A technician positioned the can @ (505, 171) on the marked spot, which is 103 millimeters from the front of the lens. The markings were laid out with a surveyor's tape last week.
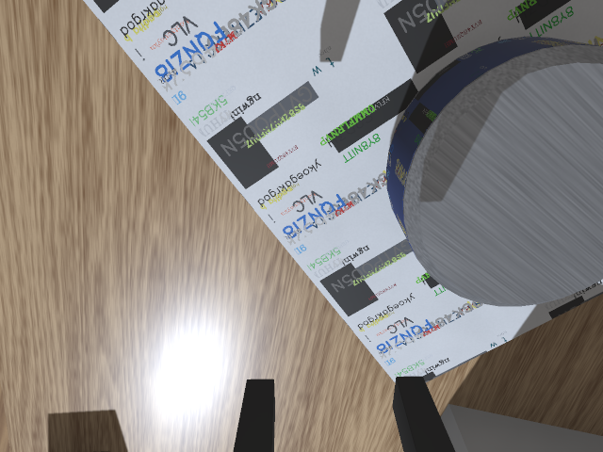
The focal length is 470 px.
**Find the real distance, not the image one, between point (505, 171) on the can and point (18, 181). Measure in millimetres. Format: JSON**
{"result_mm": 131}

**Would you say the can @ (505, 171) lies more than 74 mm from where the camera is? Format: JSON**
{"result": true}

